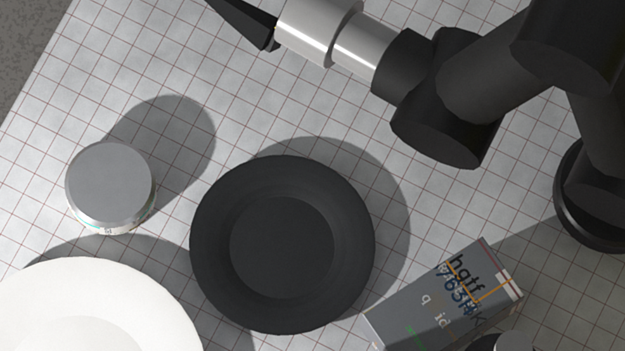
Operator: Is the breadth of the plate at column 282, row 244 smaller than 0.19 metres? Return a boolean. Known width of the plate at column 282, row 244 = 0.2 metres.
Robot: false
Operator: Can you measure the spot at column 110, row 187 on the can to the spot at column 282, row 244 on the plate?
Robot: 0.2 metres
